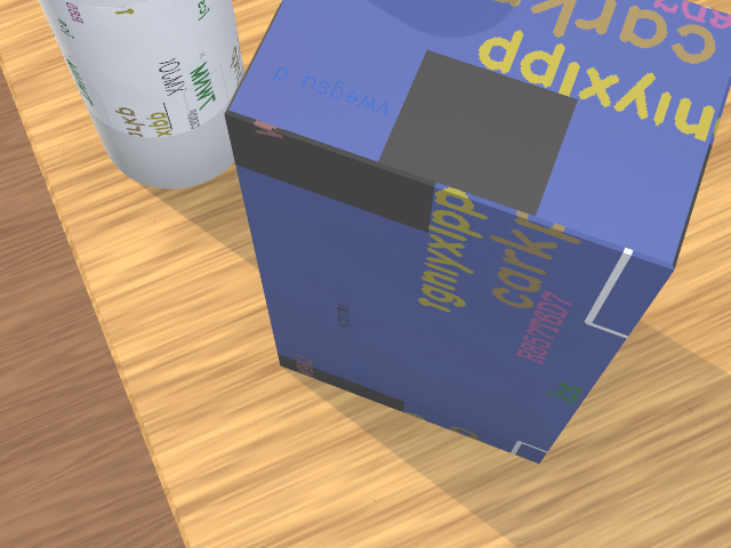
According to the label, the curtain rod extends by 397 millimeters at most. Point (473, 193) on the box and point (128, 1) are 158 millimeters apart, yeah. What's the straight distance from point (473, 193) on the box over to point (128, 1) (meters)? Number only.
0.158
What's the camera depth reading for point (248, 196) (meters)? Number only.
0.294
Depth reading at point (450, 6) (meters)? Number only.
0.266
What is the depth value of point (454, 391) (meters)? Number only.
0.379
